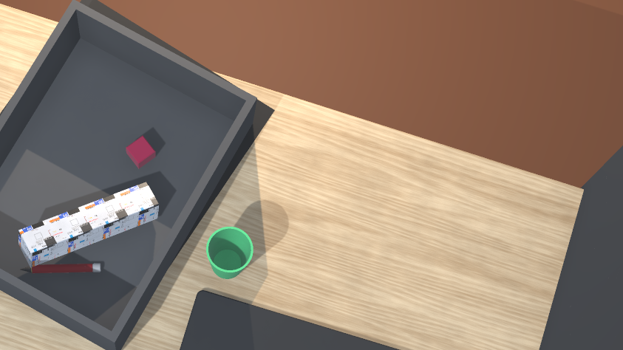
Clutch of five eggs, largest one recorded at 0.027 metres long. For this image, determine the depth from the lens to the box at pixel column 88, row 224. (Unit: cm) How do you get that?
True span ≈ 20.6 cm
Edges: (21, 250), (155, 198)
Span in pixels = √((155 − 21)² + (250 − 198)²) = 144 px
Focal length ≈ 1580 px
Distance = focal length × true span / span in pixels = 1580 × 20.6 / 144 = 226.0 cm
